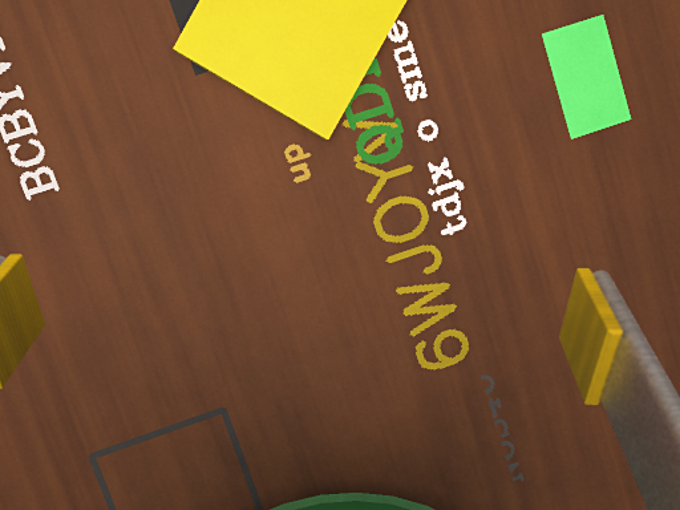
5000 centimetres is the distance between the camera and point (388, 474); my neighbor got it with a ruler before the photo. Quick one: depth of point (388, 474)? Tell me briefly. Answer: 5000 centimetres can't be right. It looks like about 24.7 centimetres.
